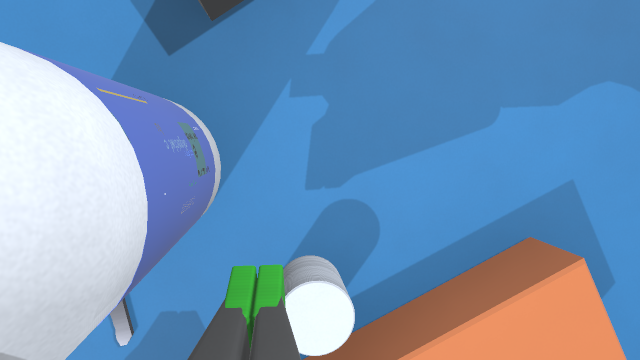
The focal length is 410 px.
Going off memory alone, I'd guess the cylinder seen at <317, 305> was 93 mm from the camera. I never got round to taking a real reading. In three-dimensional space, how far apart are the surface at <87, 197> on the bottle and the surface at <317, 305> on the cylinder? In the real scene, the surface at <87, 197> on the bottle and the surface at <317, 305> on the cylinder are separated by 98 mm, point to point.
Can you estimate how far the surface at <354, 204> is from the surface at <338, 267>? Taking depth into account, the surface at <338, 267> and the surface at <354, 204> are 27 mm apart.
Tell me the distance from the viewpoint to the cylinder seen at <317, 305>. The cylinder seen at <317, 305> is at a depth of 135 mm.
